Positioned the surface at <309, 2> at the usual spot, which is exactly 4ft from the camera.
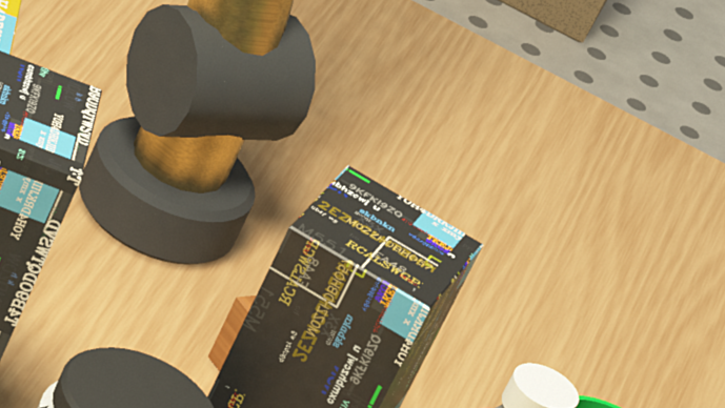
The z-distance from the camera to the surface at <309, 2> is 4ft.
